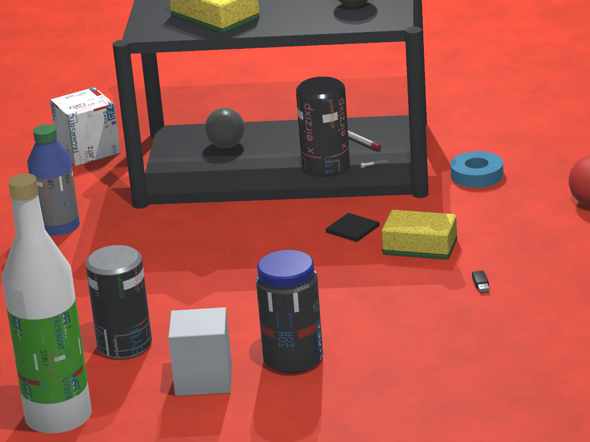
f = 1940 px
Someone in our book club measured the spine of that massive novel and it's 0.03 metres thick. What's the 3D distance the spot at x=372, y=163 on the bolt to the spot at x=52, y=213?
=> About 0.44 metres.
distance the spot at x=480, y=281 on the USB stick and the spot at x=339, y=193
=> About 0.31 metres.
